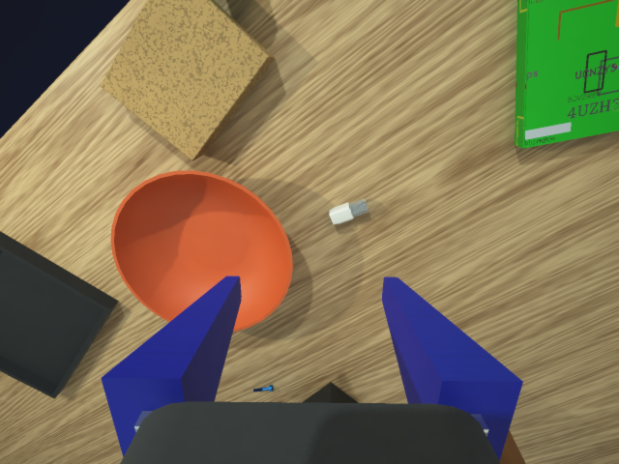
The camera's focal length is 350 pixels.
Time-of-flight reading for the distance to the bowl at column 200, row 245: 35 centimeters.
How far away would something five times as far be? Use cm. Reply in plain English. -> That would be 175 centimeters.
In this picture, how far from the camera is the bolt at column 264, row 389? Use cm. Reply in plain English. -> The depth is 42.5 centimeters.
